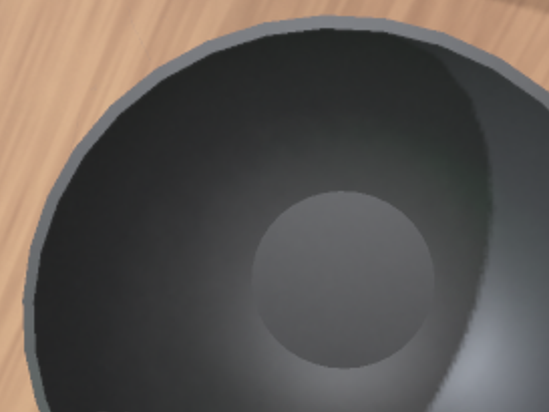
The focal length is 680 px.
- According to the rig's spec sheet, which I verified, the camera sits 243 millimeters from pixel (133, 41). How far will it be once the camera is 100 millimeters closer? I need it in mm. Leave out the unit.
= 143
